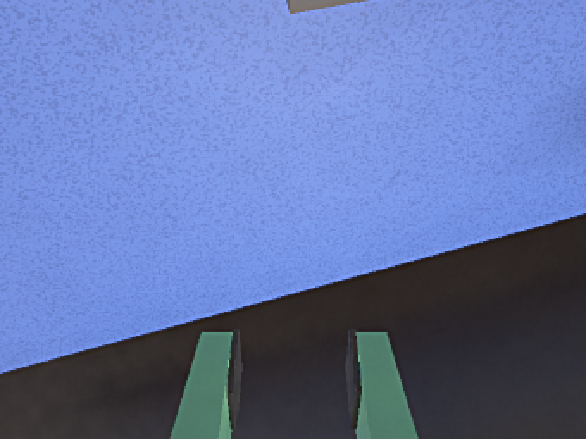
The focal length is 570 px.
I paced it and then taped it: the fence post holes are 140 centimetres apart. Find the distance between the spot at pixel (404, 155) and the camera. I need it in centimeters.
Looks like 34.5 centimetres.
